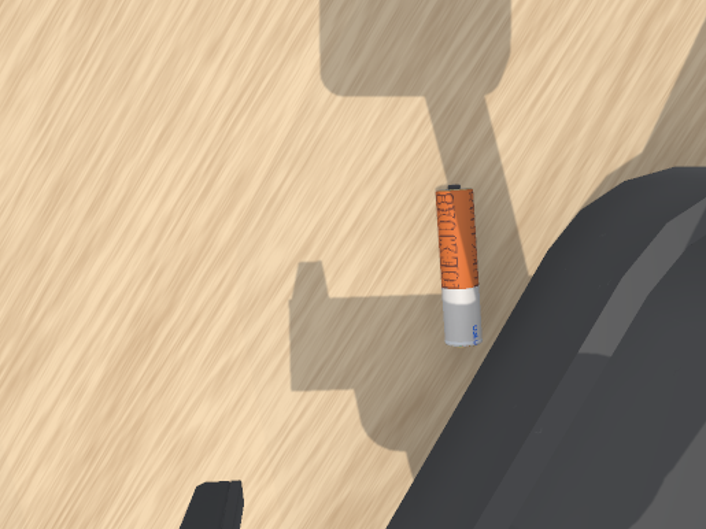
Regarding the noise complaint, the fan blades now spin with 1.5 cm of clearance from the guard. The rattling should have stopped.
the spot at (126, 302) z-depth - 23.1 cm
